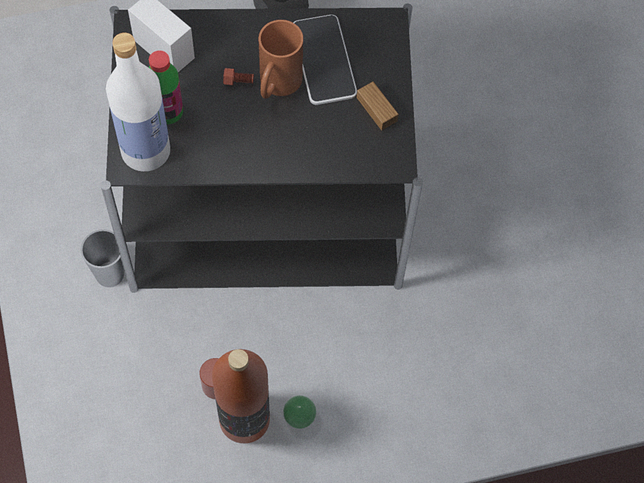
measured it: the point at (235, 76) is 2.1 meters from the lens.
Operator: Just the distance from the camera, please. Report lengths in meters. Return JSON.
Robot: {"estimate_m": 2.1}
